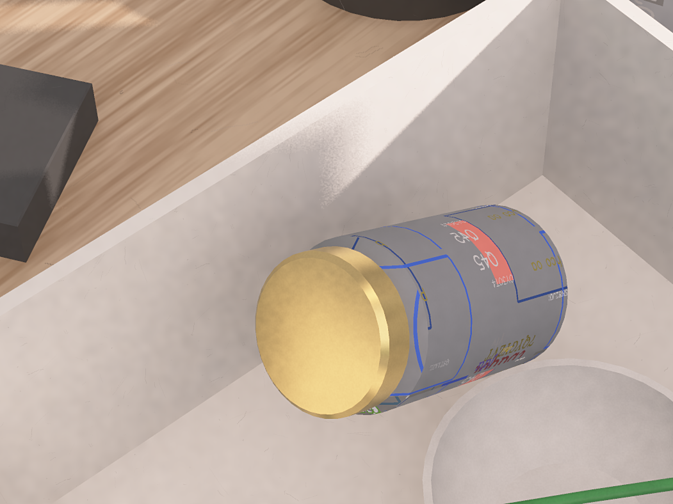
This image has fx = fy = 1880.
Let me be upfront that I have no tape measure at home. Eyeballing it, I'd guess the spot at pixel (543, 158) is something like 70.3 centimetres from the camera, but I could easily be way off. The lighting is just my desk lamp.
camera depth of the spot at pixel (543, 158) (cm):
77.8
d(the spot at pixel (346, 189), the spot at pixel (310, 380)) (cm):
9.9
